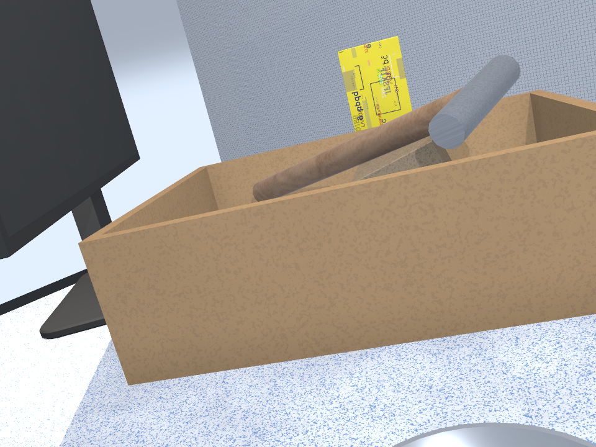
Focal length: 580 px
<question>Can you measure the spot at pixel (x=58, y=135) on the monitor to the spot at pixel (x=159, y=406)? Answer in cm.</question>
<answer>29.7</answer>
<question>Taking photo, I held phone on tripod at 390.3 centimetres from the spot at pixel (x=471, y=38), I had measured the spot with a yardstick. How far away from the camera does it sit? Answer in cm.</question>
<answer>390.3</answer>
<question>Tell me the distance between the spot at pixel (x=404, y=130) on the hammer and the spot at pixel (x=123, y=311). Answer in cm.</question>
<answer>26.4</answer>
